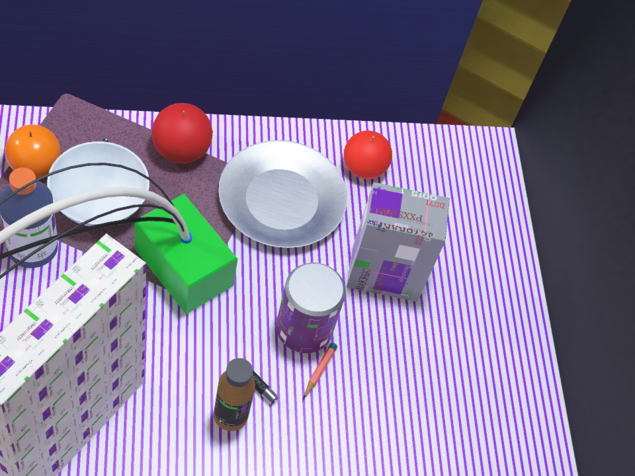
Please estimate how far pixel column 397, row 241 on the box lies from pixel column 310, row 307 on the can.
approximately 0.5 ft
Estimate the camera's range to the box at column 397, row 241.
approximately 4.4 ft
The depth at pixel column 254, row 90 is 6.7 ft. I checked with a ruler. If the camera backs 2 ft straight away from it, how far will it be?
8.7 ft
